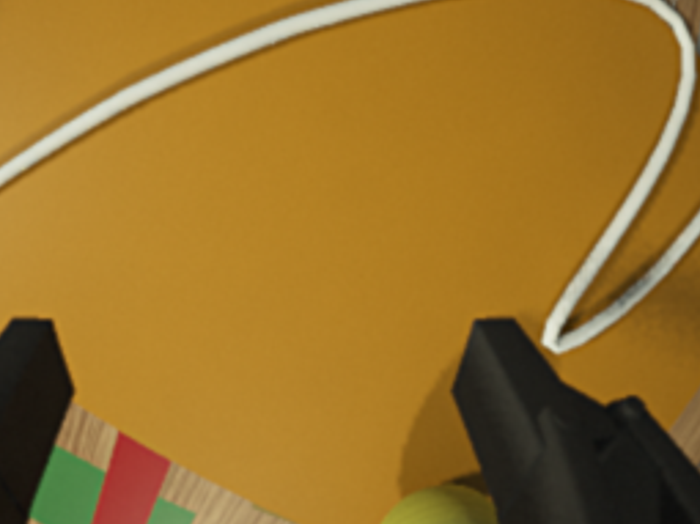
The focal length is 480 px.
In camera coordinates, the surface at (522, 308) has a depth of 18 cm.
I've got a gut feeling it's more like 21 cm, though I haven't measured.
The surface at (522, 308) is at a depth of 18 cm.
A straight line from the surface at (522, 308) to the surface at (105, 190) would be 17 cm long.
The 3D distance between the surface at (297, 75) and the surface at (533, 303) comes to 12 cm.
